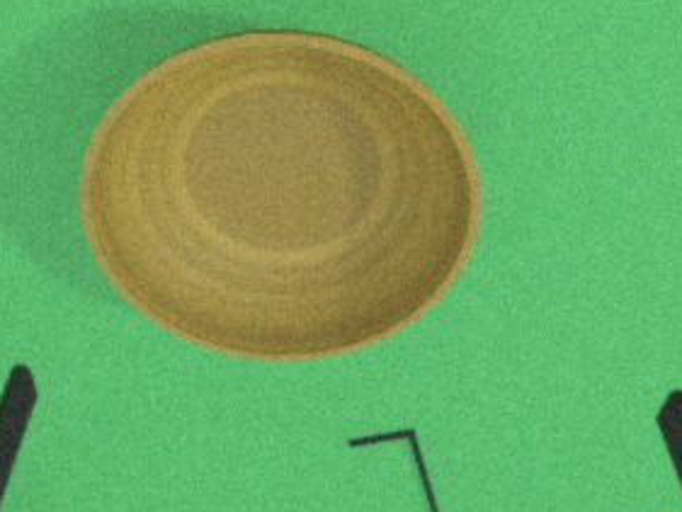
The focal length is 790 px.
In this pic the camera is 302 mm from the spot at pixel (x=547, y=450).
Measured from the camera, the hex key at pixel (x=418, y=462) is 300 mm away.
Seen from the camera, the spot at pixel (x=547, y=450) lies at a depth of 302 mm.
